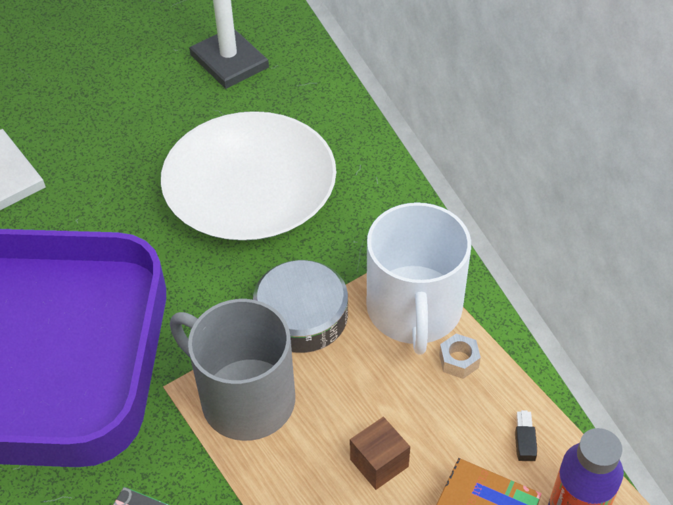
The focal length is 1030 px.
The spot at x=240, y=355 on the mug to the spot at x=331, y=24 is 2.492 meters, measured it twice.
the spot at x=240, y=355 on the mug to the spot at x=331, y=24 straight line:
2.492 meters
